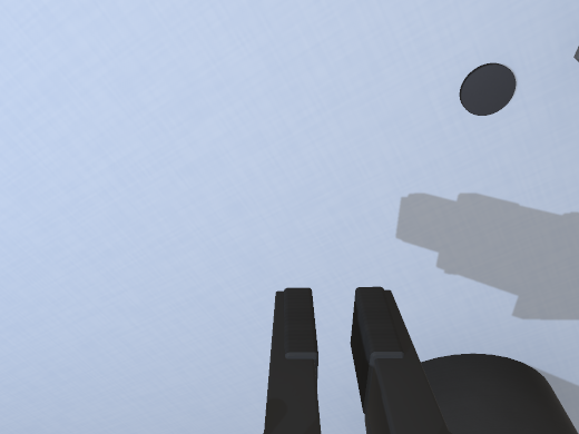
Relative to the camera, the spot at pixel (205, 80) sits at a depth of 0.16 m.
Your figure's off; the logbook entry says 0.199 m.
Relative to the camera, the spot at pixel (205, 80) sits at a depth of 0.199 m.
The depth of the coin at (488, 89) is 0.198 m.
